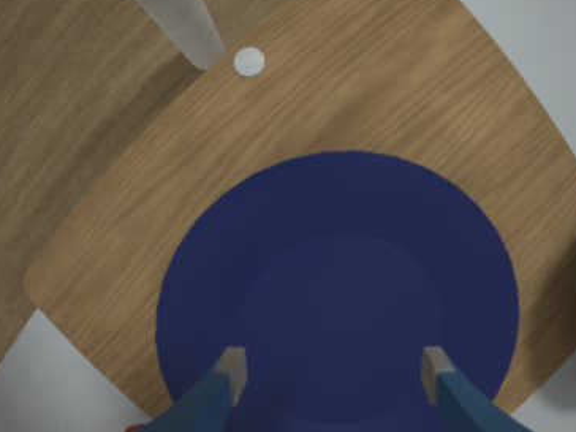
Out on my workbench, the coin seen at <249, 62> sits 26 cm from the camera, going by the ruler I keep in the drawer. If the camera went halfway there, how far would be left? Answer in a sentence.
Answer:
Going by the figure you gave, it's 13 cm.
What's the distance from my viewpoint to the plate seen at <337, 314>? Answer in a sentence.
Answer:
The distance between the lens and the plate seen at <337, 314> is 27.7 cm.
